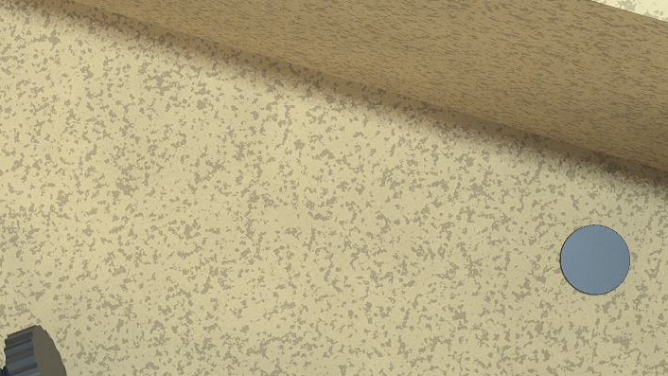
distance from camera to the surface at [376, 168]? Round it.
62 cm.
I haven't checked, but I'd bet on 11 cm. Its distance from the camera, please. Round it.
62 cm.
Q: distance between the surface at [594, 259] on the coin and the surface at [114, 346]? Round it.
15 cm.
